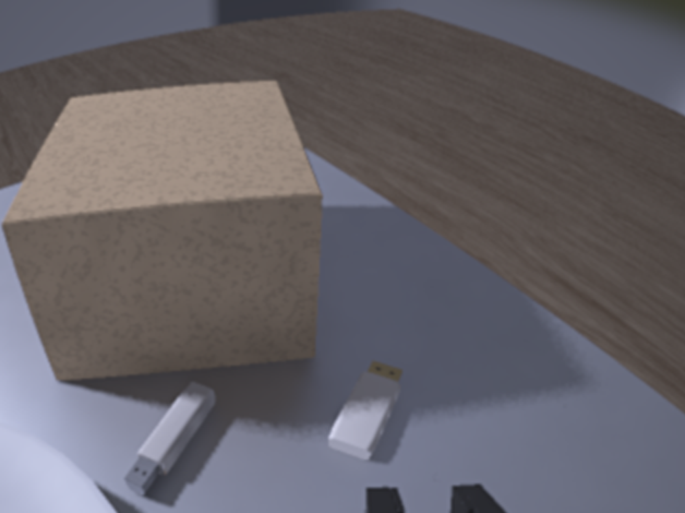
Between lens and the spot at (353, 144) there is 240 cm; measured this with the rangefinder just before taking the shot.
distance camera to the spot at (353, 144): 240 cm.
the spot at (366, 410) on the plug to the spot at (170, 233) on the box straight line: 10 cm.
